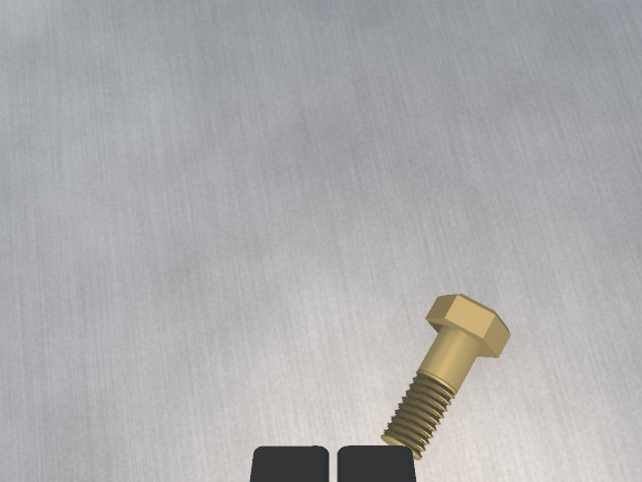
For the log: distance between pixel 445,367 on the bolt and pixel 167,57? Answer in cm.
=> Roughly 11.3 cm
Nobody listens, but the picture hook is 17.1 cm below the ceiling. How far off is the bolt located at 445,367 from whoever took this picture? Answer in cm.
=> Roughly 18.1 cm
